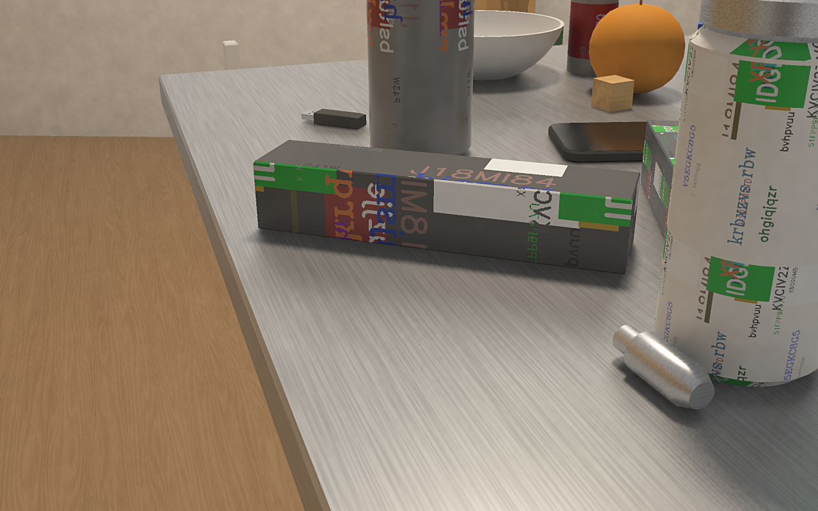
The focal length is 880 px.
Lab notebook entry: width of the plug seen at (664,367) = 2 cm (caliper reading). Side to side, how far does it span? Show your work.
Actual size = 2.0 cm (your figure)
No estimate is needed, so the answer is 2.0 cm.
